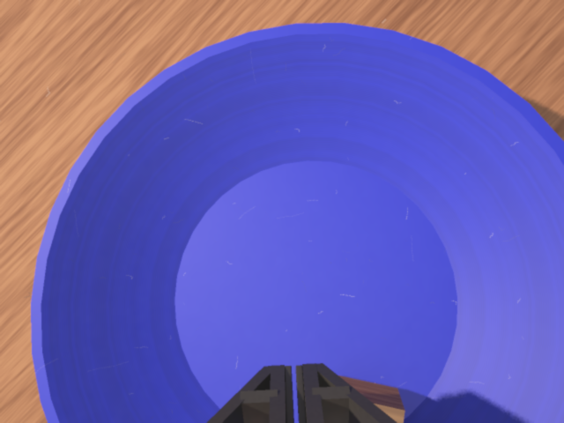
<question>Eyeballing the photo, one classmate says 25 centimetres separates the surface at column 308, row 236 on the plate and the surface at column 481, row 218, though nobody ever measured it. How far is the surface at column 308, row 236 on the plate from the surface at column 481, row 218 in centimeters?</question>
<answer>4.6</answer>
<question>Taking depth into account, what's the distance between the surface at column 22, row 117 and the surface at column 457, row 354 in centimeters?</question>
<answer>15.6</answer>
